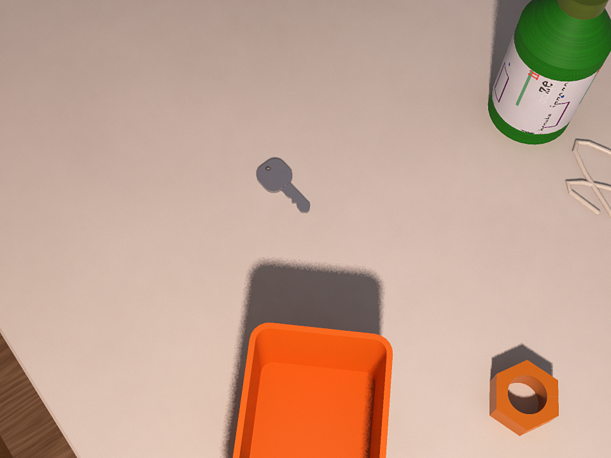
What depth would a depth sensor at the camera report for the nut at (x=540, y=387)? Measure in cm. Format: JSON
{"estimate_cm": 52}
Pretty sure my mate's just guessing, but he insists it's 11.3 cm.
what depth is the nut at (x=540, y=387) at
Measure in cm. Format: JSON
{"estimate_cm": 52}
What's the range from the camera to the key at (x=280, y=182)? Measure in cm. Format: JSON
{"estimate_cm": 58.9}
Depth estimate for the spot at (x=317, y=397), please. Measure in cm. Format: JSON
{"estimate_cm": 52.7}
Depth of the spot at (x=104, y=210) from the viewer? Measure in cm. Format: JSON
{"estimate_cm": 58.2}
